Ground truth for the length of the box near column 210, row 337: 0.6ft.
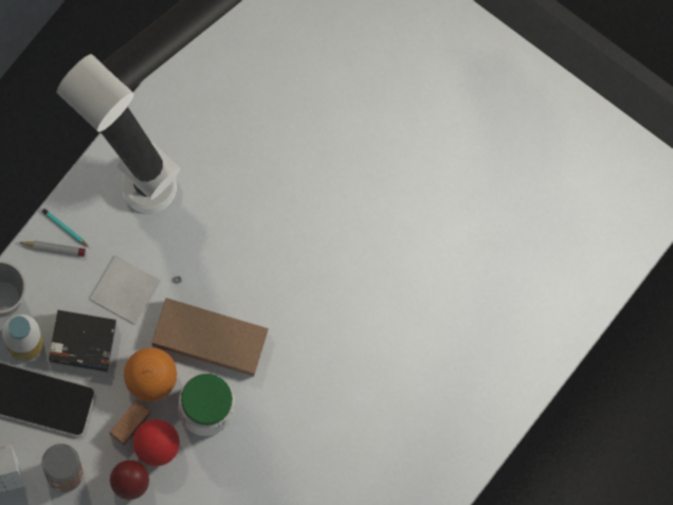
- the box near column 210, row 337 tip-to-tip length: 0.6ft
